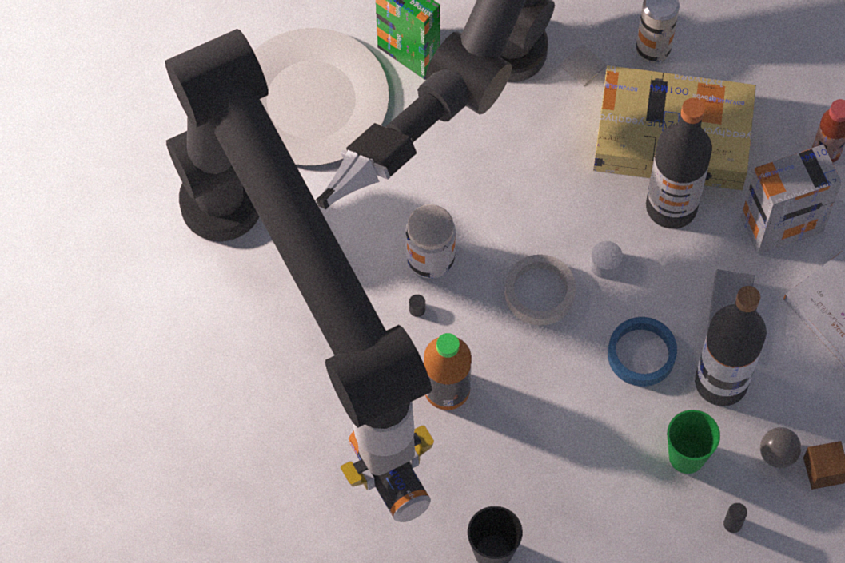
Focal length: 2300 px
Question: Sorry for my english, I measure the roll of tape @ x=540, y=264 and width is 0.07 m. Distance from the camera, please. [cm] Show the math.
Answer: Real size ≈ 7.0 cm, as given
Endpoints: (505, 289), (575, 289)
Apparent size = 575 − 505 = 70 px
Depth = focal length × real size / apparent size = 2300 × 7.0 / 70 = 230.0 cm
